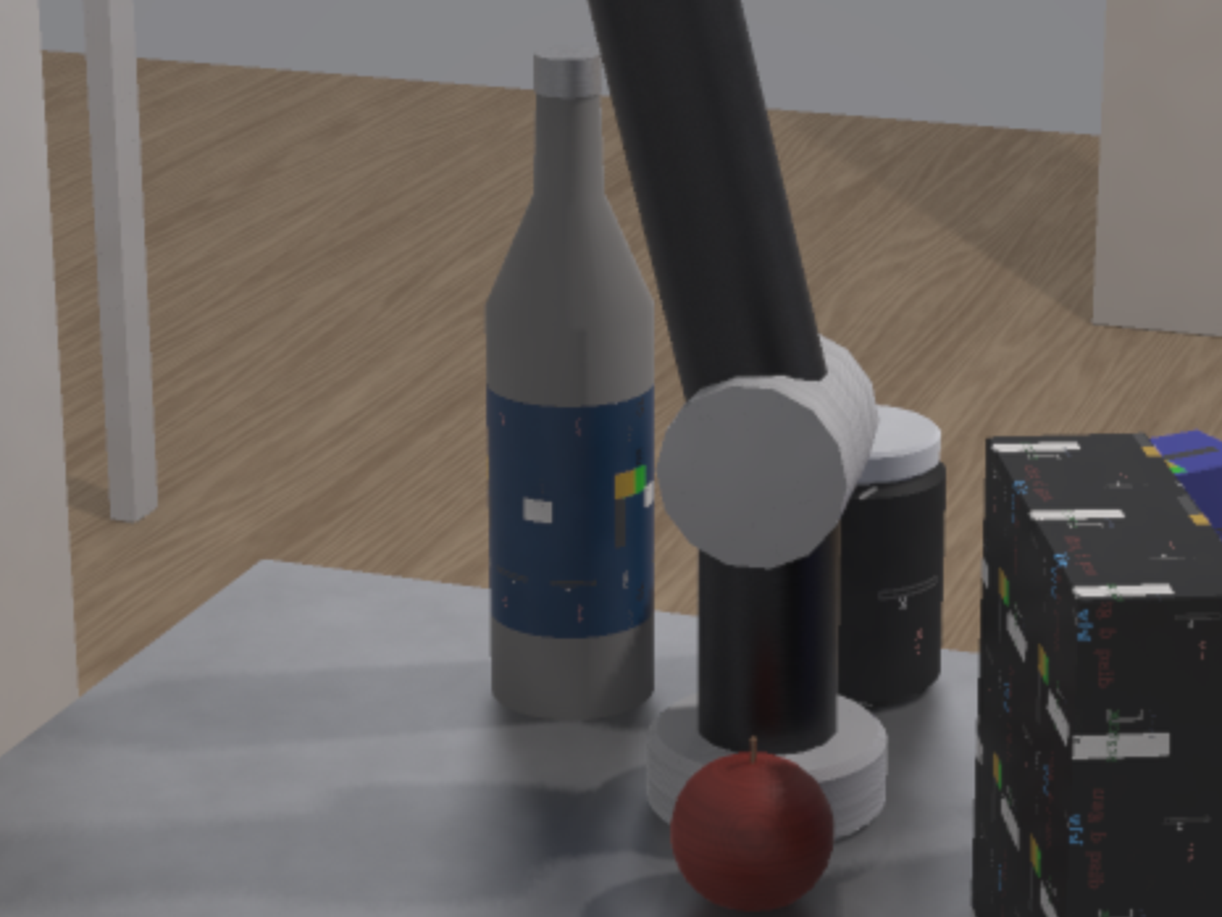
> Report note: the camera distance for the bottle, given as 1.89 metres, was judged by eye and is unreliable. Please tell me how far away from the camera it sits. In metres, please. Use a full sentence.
The z-distance from the camera to the bottle is 1.43 metres.
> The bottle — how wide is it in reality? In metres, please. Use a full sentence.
The physical width of the bottle comes out to 0.07 metres.
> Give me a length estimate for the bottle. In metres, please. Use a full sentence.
The overall length of the bottle works out to 0.31 metres.
